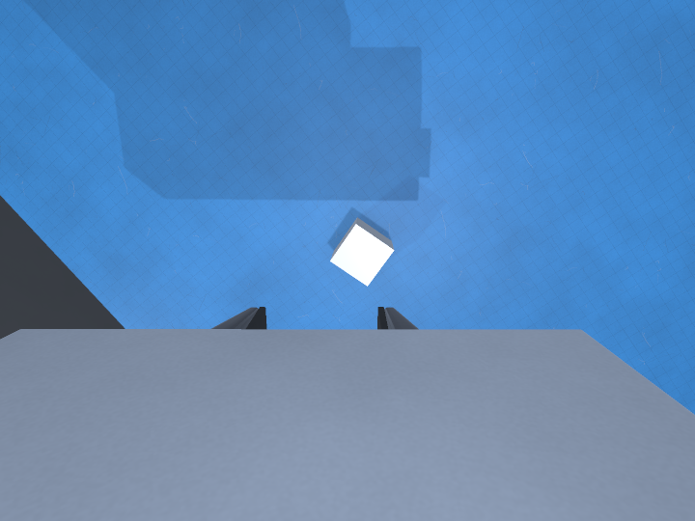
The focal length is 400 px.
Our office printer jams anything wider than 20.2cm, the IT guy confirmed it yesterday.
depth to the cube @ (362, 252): 25.9cm.
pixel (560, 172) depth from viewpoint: 26.9cm.
